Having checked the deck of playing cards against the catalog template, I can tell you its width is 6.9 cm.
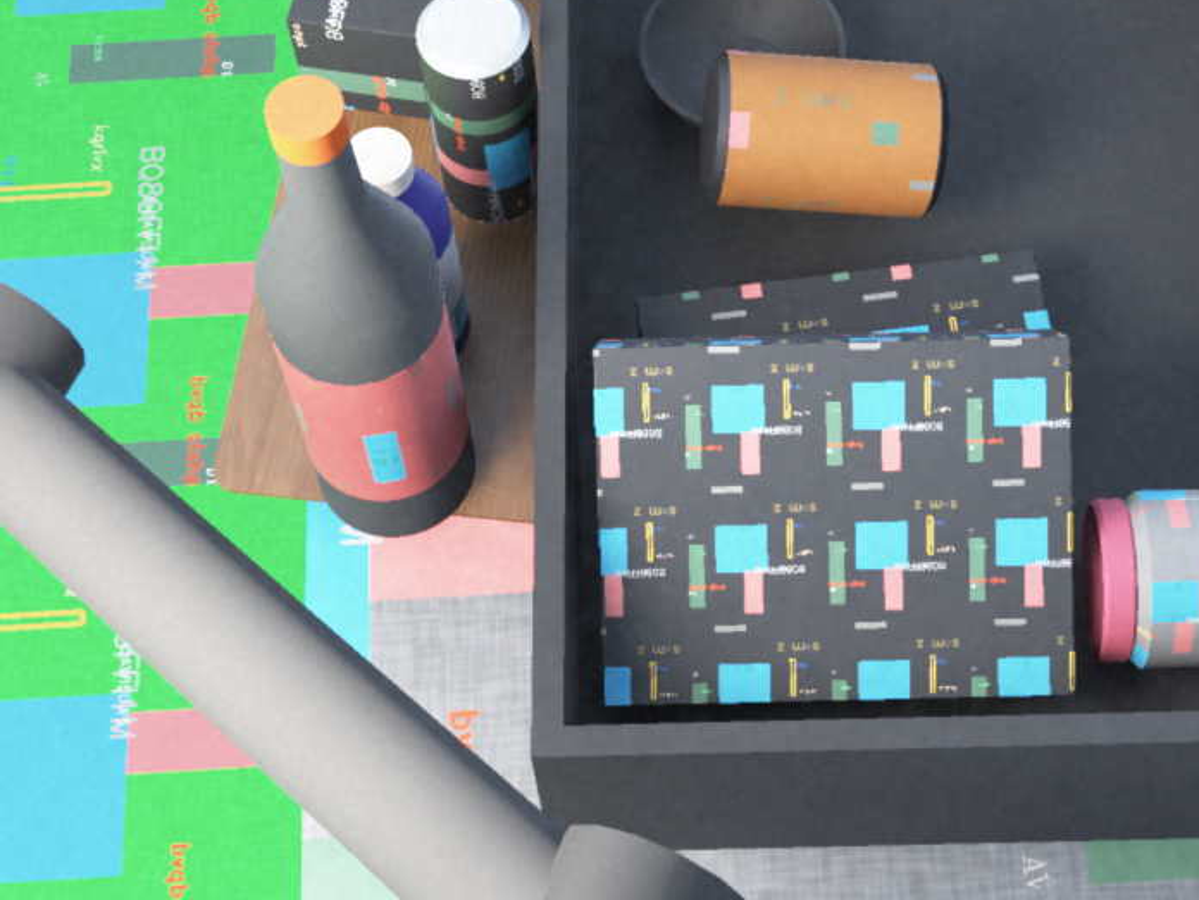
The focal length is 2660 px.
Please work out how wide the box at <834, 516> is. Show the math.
Depth ≈ 115.2 cm
Opposite edges: (599, 522), (1073, 511)
Apparent span = sqrt((1073 - 599)^2 + (522 - 511)^2) = 474 px
Real span = depth * apparent span / focal length = 115.2 * 474 / 2660 = 20.5 cm
